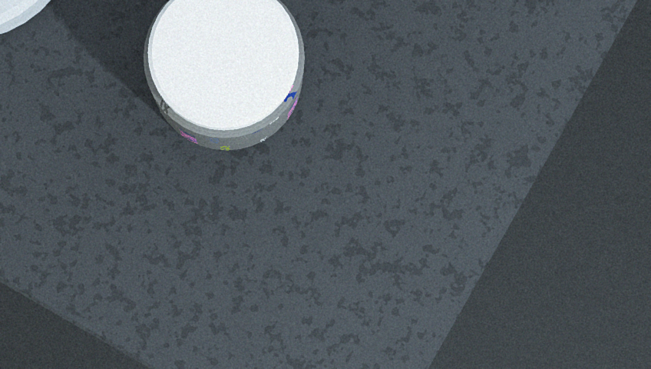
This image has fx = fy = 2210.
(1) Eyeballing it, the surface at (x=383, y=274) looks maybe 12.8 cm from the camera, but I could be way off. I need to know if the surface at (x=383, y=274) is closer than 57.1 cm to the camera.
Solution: No.
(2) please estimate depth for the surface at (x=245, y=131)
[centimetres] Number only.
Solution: 109
